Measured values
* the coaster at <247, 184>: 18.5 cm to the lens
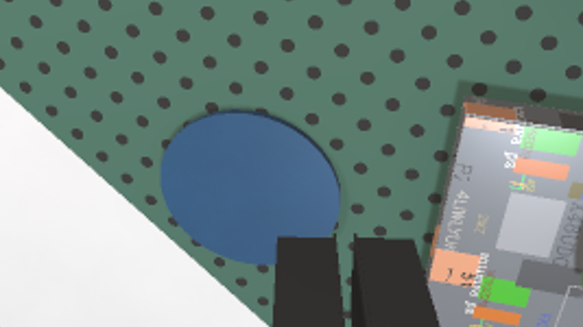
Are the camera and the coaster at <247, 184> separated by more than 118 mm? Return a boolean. true
